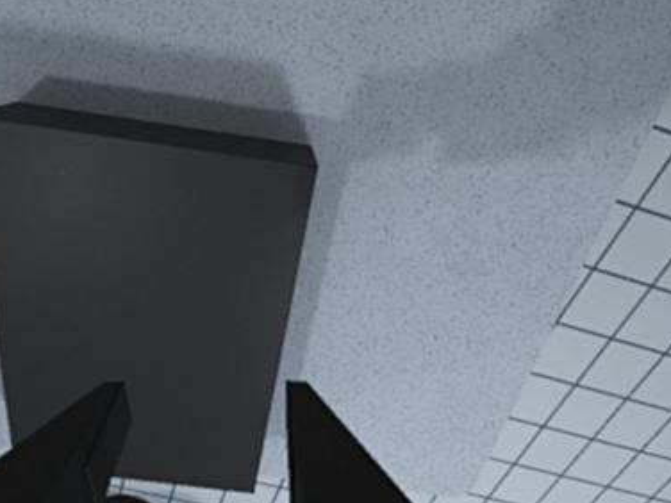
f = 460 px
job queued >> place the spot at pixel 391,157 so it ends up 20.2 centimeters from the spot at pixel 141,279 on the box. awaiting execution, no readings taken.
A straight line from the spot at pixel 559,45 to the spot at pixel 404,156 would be 9.7 centimeters long.
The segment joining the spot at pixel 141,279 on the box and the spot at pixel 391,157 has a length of 16.5 centimeters.
